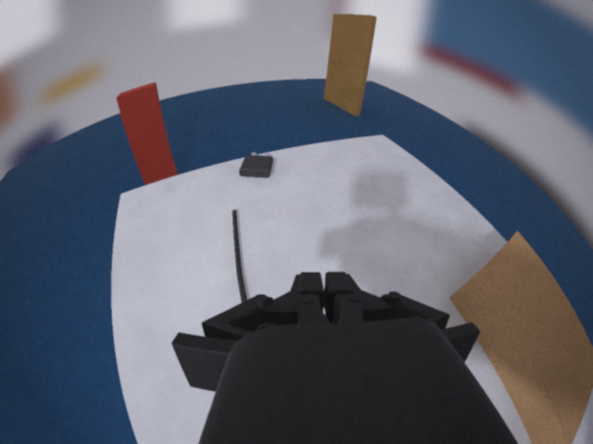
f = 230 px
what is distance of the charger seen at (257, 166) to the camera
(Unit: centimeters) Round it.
31 centimeters
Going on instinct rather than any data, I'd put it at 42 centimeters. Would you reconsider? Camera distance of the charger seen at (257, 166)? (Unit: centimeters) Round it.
31 centimeters
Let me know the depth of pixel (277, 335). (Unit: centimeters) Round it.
4 centimeters
